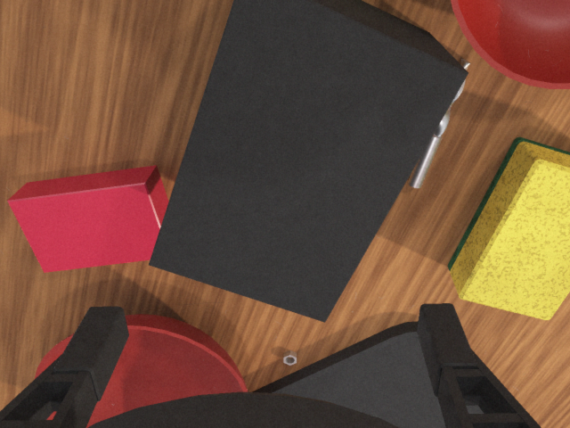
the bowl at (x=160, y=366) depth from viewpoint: 15.6 in.
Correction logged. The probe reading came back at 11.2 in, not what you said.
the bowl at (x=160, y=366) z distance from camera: 11.2 in.
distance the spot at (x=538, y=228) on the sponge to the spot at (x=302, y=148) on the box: 4.4 in.
